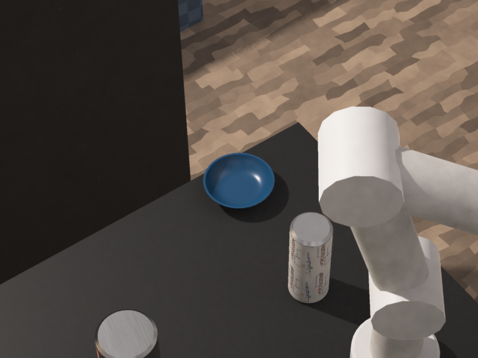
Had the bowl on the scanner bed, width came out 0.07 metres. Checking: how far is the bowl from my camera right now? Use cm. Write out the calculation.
True size ≈ 7.0 cm (given)
Edges: (203, 180), (274, 180)
Size in the image = 274 - 203 = 71 px
Focal length ≈ 1200 px
Distance from the camera = focal length · true size / size in the image = 1200 · 7.0 / 71 = 118.3 cm
